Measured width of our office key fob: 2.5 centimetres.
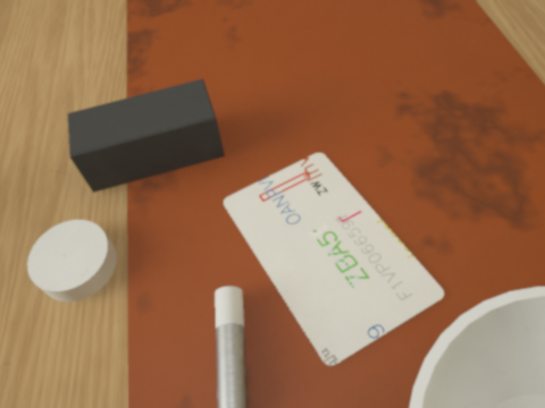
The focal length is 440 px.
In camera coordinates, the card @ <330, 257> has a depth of 18.2 centimetres.
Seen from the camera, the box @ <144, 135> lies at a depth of 19.1 centimetres.
